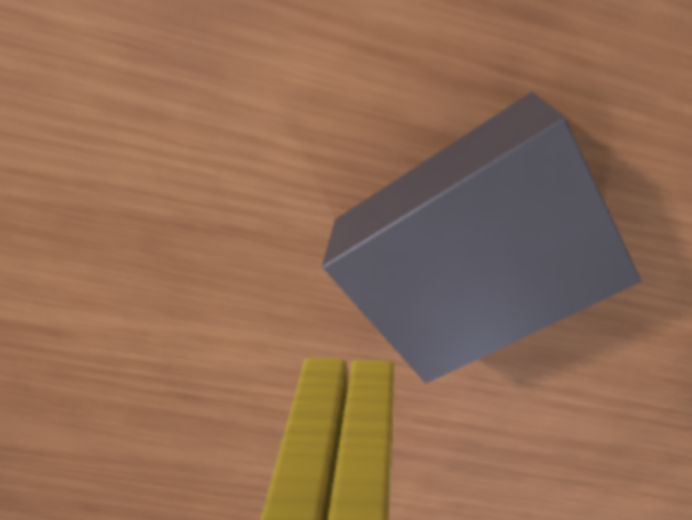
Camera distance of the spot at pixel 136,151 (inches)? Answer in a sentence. The depth is 8.8 inches.
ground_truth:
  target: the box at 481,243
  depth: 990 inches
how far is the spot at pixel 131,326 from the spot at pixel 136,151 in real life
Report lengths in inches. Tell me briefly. Straight line: 4.3 inches.
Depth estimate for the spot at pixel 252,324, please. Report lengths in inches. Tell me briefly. Around 10.6 inches.
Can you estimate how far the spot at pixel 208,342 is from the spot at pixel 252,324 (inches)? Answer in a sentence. That's roughly 1.3 inches.
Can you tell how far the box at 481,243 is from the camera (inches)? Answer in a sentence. Roughly 6.9 inches. The 990 inches figure must have the wrong number or unit.
